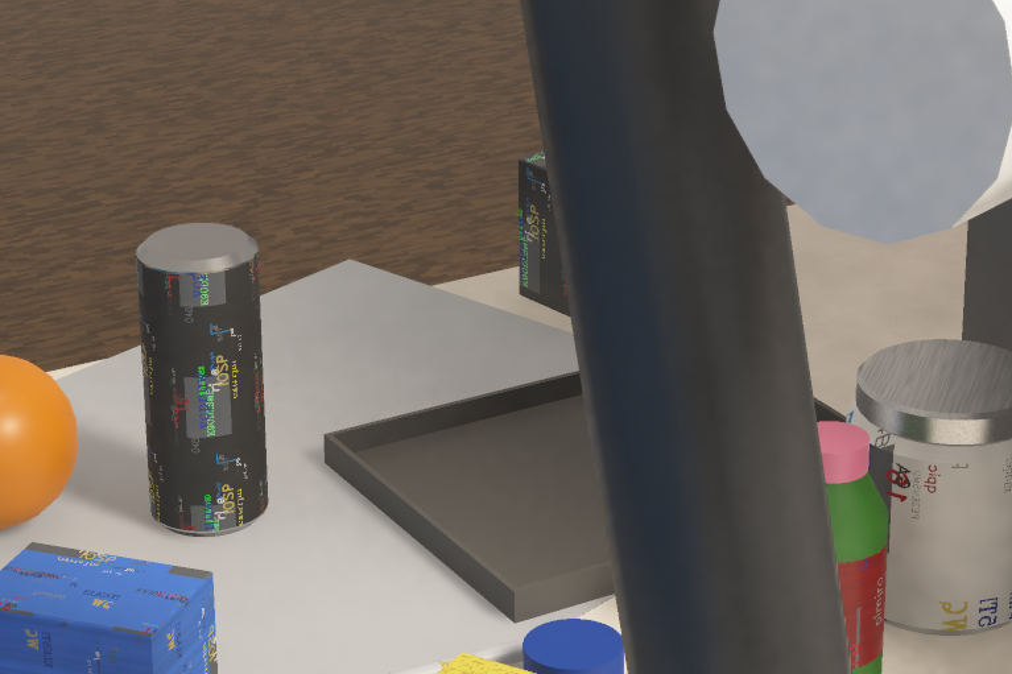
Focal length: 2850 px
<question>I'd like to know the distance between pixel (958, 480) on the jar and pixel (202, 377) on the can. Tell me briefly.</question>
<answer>Estimated: 334 millimetres.</answer>
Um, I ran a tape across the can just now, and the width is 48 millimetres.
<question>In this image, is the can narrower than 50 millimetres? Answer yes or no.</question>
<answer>Yes</answer>
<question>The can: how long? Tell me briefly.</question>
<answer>130 millimetres end to end.</answer>
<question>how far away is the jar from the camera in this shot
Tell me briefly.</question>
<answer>Depth: 1085 millimetres.</answer>
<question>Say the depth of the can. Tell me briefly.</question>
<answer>That's 1154 millimetres.</answer>
